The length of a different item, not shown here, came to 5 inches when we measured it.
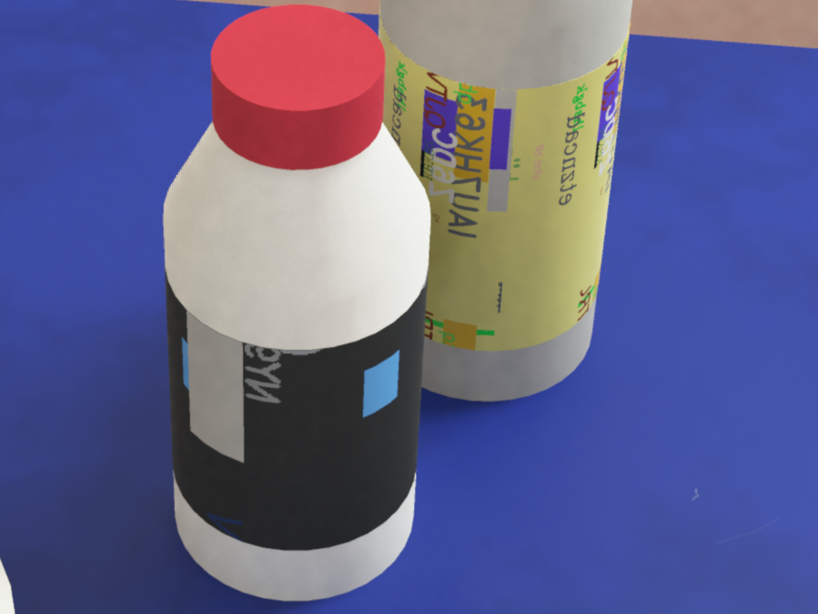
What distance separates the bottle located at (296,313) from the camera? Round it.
roughly 17 inches
